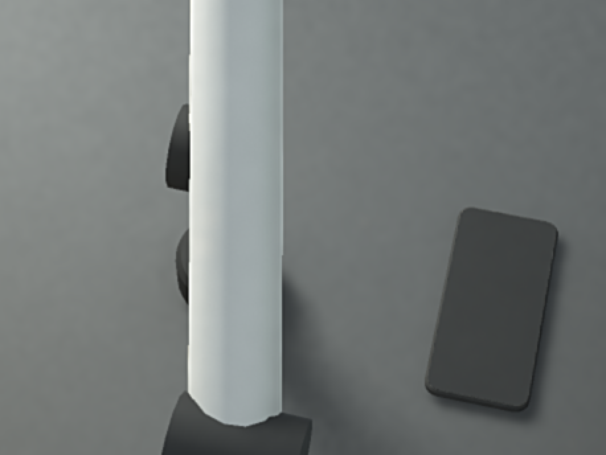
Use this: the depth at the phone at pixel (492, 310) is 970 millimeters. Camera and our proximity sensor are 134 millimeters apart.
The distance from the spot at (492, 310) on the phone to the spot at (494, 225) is 52 millimeters.
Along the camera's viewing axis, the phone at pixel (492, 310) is 970 millimeters out.
